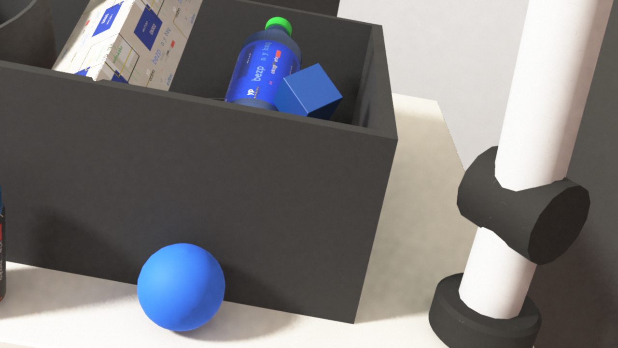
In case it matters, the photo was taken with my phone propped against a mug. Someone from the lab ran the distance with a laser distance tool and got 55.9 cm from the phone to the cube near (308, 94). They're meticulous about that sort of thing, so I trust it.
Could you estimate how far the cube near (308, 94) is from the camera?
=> 55.9 cm
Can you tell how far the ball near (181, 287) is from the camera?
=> Roughly 45.6 cm
